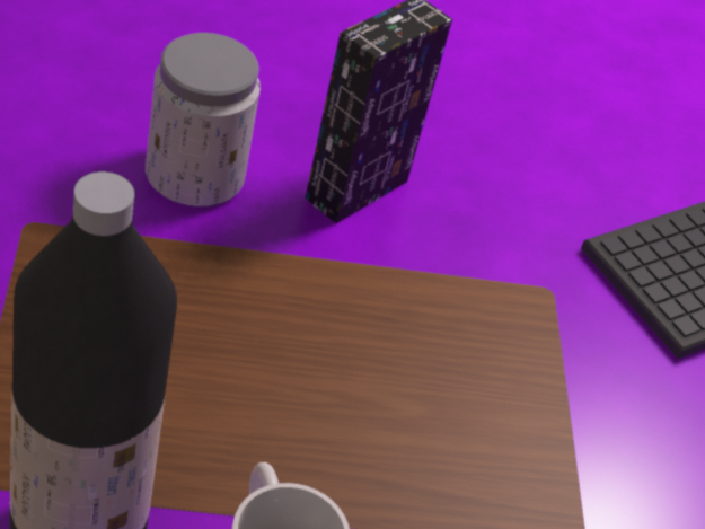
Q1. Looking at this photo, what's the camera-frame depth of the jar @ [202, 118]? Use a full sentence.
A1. In camera coordinates, the jar @ [202, 118] has a depth of 43.4 inches.

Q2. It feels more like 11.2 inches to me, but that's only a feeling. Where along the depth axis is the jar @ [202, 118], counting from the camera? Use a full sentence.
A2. The distance between the lens and the jar @ [202, 118] is 43.4 inches.

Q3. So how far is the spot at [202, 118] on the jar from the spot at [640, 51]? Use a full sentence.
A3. The direct distance between the spot at [202, 118] on the jar and the spot at [640, 51] works out to 21 inches.

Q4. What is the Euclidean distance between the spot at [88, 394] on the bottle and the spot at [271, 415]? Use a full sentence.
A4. Measured point to point, the spot at [88, 394] on the bottle and the spot at [271, 415] are 11.2 inches apart.

